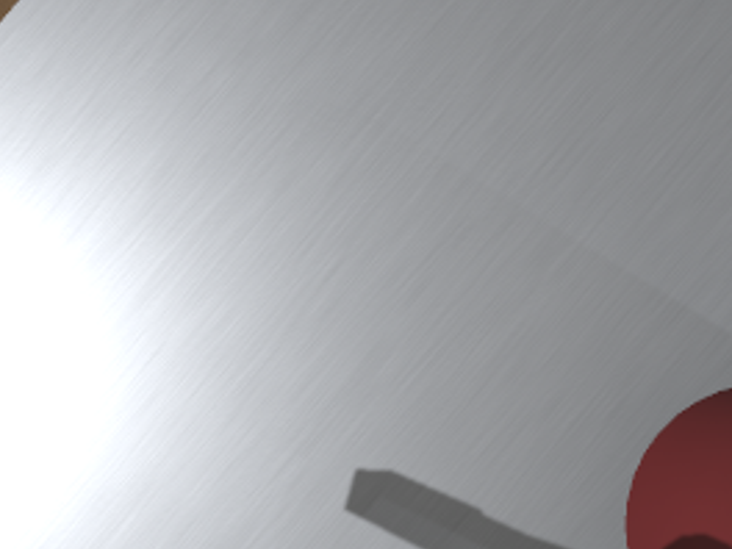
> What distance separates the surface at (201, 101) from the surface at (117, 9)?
0.032 metres
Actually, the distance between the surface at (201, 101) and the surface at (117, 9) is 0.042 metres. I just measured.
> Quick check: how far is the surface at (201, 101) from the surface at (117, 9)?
0.042 metres
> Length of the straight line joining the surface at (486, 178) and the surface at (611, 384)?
0.076 metres
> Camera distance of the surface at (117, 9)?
0.268 metres
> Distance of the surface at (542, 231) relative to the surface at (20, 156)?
0.173 metres
